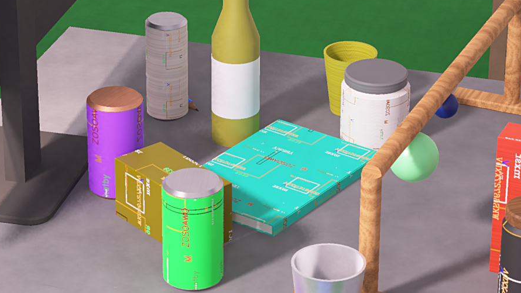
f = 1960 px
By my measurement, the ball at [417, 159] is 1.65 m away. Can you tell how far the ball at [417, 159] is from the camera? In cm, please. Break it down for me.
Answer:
Distance ≈ 165.0 cm (given)
There's nothing to calculate: the depth is 165.0 cm.
